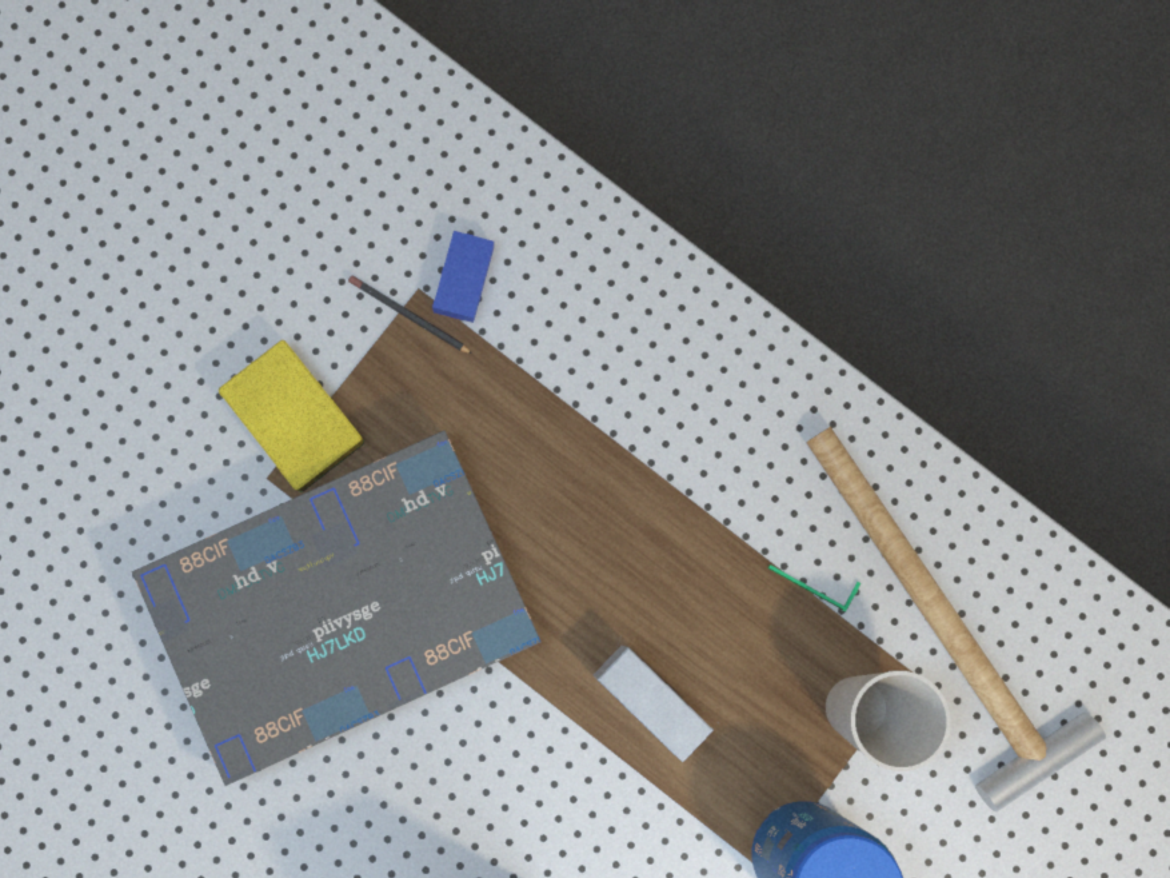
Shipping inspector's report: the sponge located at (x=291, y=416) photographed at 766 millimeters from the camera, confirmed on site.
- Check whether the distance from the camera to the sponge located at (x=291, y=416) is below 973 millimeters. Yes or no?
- Yes.
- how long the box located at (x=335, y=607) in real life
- Roughly 202 millimeters.
